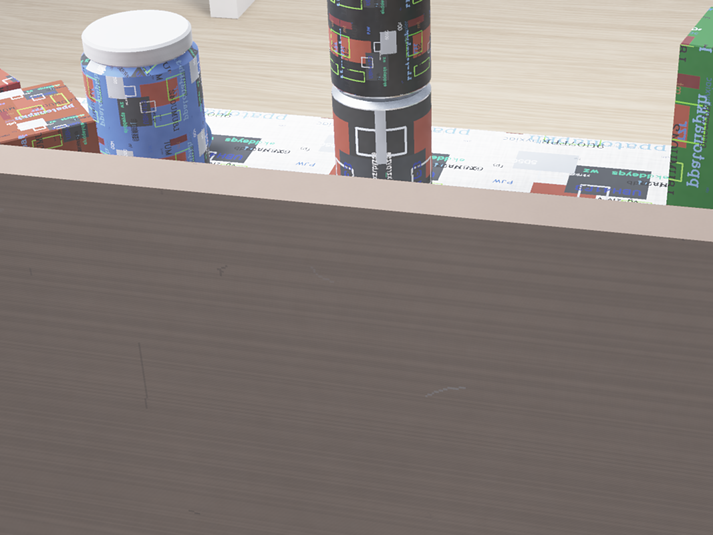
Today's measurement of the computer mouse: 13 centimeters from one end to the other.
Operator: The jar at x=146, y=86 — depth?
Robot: 99.9 centimeters
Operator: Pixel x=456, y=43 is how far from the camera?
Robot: 372.7 centimeters
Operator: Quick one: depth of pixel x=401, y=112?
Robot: 99.1 centimeters
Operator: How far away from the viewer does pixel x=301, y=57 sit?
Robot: 368.1 centimeters
